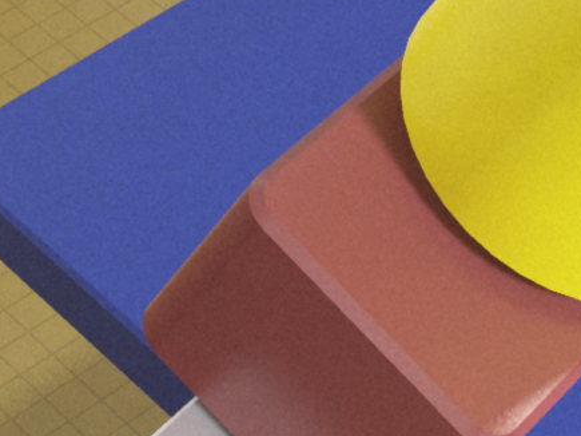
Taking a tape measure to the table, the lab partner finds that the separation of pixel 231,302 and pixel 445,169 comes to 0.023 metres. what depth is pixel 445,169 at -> 0.251 metres.
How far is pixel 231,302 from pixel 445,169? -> 0.023 metres.
